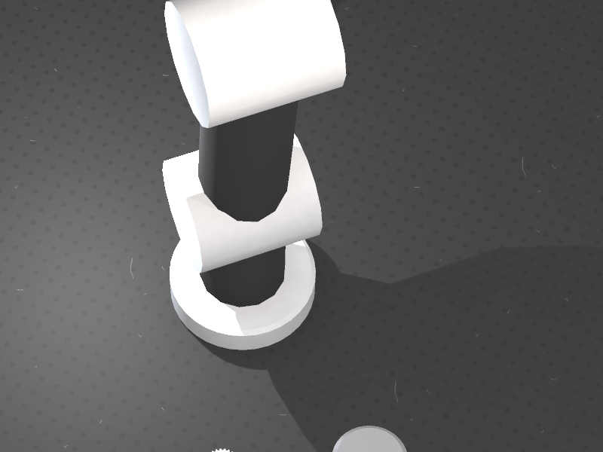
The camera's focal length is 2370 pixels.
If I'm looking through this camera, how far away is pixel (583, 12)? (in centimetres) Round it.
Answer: 244 centimeters.
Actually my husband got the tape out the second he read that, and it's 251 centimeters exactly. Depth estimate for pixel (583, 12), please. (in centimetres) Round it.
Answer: 251 centimeters.
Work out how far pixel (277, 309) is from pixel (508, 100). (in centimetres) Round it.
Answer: 36 centimeters.
